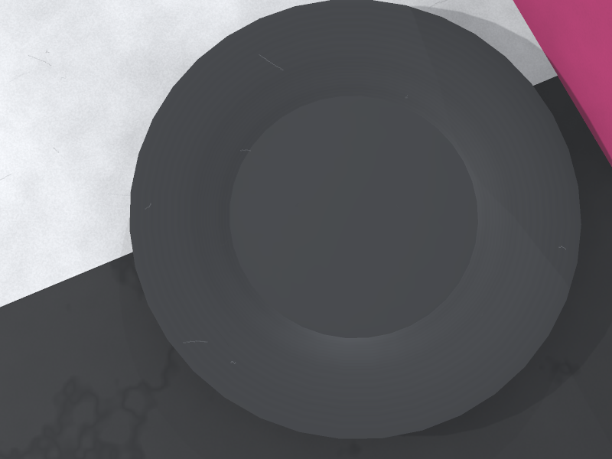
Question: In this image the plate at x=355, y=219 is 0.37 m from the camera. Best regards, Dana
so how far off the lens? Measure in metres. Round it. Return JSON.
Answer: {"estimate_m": 0.37}

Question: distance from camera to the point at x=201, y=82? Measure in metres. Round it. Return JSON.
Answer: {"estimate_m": 0.37}

